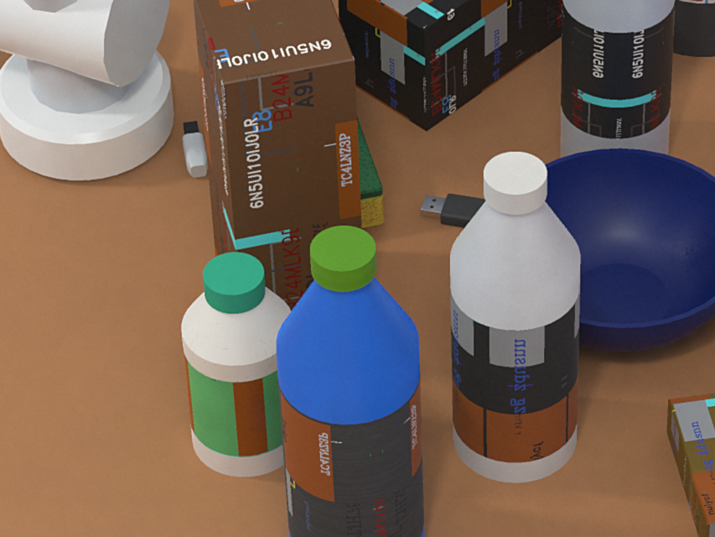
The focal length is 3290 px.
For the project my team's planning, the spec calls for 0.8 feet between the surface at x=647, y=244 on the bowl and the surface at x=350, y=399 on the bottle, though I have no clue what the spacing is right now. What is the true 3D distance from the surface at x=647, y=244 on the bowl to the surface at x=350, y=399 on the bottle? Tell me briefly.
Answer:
Somewhere around 1 foot.
